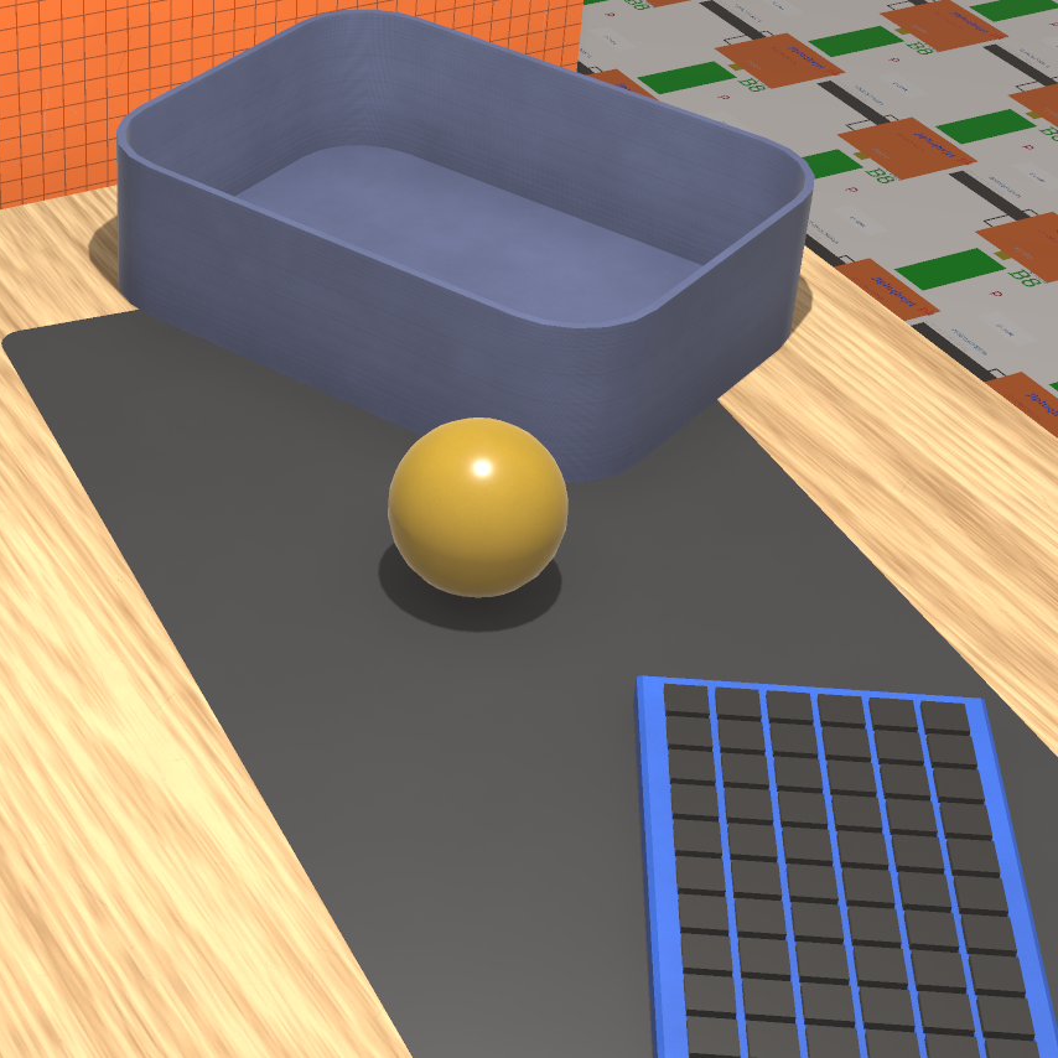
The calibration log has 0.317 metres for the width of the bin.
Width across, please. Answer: 0.317 metres.
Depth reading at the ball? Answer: Approximately 1.02 metres.
